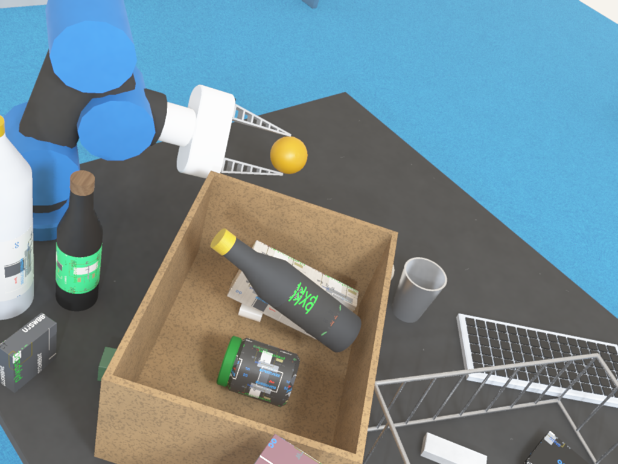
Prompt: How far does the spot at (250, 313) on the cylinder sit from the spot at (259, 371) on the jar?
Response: 15.1 centimetres

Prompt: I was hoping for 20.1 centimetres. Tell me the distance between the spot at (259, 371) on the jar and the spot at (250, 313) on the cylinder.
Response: 15.1 centimetres

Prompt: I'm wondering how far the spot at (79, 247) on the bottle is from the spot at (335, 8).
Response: 322.4 centimetres

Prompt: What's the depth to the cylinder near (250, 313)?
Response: 108.3 centimetres

